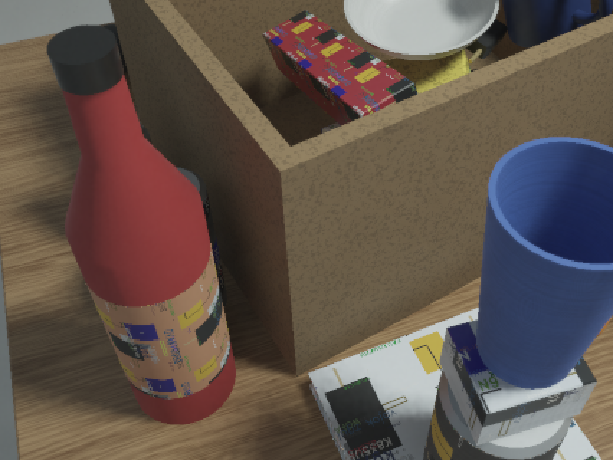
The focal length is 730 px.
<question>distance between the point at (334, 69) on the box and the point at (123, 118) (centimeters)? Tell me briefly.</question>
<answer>Somewhere around 22.7 cm.</answer>
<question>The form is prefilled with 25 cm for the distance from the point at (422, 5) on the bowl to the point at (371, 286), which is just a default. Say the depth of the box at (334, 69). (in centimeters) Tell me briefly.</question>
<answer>Estimated at 53.7 cm.</answer>
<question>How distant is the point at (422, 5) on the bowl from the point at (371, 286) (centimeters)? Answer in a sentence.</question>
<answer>My estimate is 25.6 cm.</answer>
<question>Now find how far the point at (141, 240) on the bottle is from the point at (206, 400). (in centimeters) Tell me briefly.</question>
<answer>Close to 17.7 cm.</answer>
